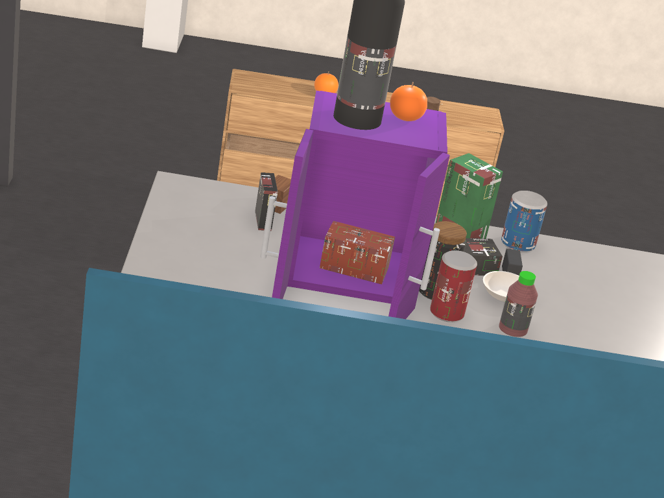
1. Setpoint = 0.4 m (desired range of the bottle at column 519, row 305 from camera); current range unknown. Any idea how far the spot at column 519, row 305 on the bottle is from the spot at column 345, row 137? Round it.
0.5 m.
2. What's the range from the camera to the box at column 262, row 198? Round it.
2.7 m.
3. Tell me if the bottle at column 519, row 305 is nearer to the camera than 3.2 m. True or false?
True.
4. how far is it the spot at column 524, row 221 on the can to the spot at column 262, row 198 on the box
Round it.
0.5 m.
